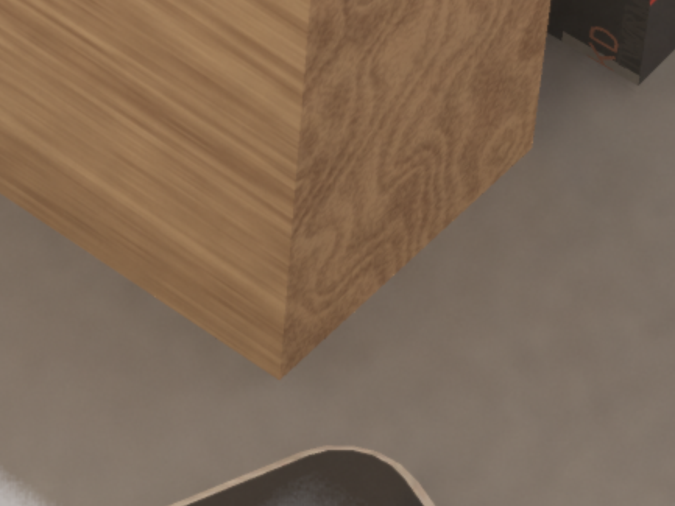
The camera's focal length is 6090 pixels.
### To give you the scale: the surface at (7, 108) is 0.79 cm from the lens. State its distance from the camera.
That 0.79 cm doesn't fit this picture. I'd estimate 0.788 metres.

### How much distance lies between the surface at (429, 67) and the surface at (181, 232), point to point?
Straight line: 0.039 metres.

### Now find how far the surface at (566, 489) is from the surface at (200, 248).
It comes to 0.056 metres.

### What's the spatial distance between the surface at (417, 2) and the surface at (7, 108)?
~0.063 metres

